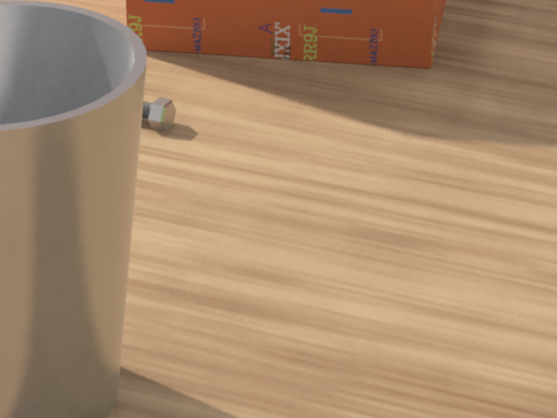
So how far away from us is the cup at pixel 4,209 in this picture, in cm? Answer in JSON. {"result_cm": 47.3}
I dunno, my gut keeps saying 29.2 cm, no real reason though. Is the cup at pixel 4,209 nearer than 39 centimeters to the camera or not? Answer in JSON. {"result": false}
